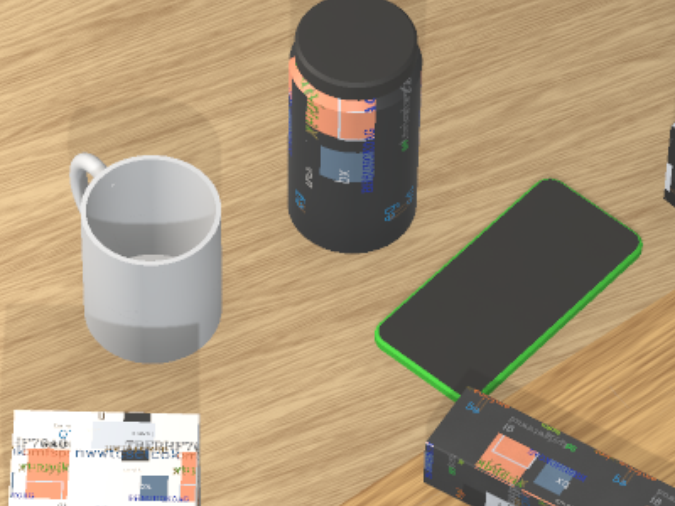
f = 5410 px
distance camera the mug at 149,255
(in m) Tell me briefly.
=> 3.05 m, roughly.
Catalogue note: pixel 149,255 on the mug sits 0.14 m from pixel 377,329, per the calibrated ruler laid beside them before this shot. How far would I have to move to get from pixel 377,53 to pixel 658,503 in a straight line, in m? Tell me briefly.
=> 0.29 m
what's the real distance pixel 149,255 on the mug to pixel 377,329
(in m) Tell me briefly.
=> The answer is 0.14 m.
